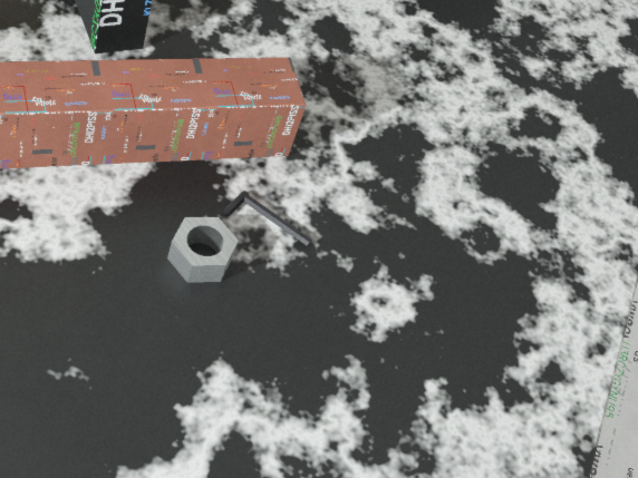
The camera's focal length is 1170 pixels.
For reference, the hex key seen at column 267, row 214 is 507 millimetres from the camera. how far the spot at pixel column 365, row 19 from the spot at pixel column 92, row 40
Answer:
143 millimetres.
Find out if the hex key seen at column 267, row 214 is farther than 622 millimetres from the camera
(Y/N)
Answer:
N.
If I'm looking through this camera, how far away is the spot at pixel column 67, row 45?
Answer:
539 millimetres.
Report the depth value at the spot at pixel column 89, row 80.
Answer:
482 millimetres.
